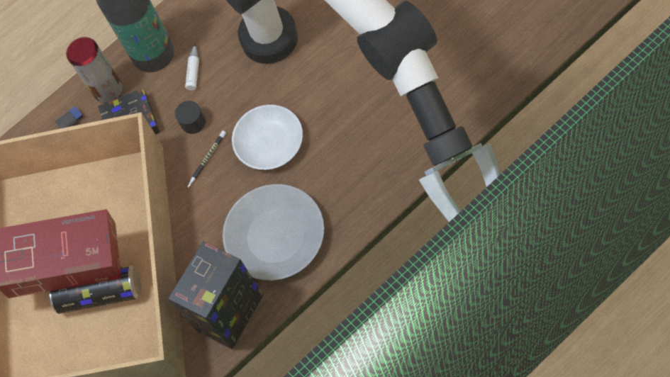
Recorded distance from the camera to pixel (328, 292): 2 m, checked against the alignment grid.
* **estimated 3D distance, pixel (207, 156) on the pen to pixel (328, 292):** 0.6 m
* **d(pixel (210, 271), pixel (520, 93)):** 0.5 m
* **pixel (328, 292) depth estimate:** 2 m
